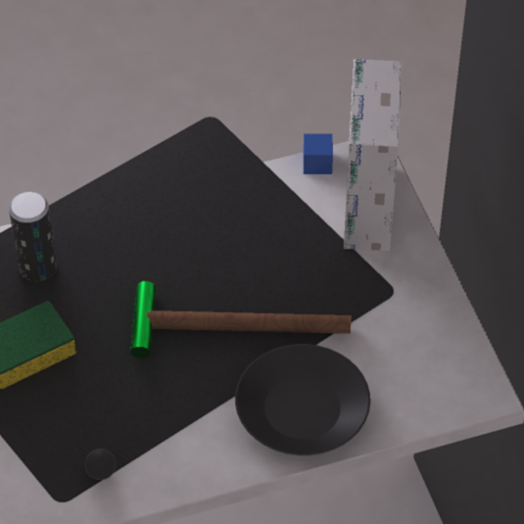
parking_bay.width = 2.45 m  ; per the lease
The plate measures 0.17 m across.
